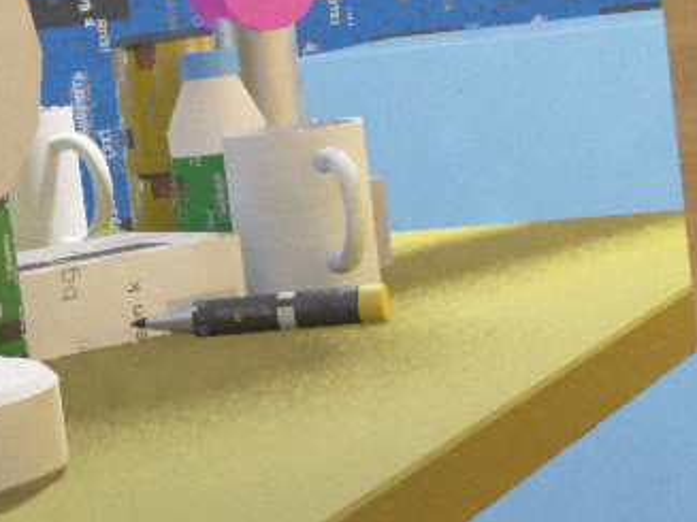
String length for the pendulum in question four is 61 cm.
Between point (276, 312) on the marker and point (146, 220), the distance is 20.1 cm.
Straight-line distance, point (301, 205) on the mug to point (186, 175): 8.6 cm.
